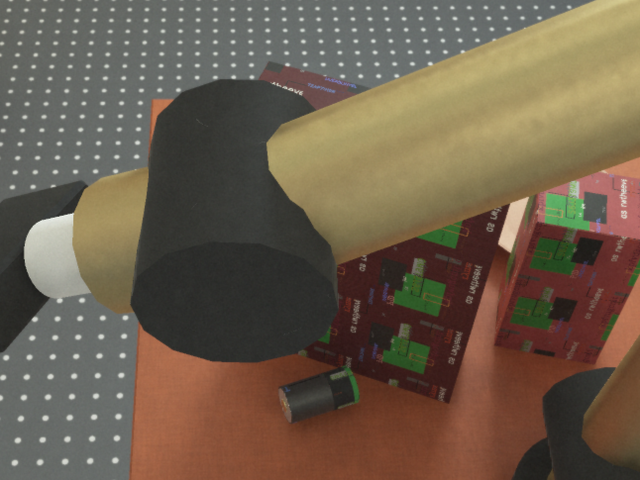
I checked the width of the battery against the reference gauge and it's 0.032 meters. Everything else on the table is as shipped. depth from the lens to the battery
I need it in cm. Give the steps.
Real size = 3.2 cm (your figure)
Edges: (313, 376), (325, 413)
Size in the image = sqrt((325 - 313)^2 + (413 - 376)^2) = 39 px
Focal length: about 1000 px
Distance = focal length * real size / size in the image = 1000 * 3.2 / 39 = 82.1 cm
